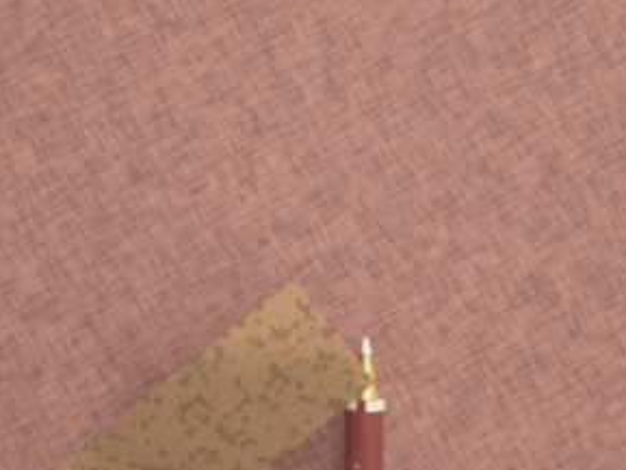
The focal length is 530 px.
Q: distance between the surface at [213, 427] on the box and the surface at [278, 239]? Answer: 106 millimetres
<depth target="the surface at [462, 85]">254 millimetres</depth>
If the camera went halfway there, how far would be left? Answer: 127 millimetres
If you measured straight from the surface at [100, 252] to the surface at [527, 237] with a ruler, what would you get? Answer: 188 millimetres
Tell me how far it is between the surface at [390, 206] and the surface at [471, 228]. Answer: 37 millimetres
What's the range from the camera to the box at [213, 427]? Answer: 137 millimetres
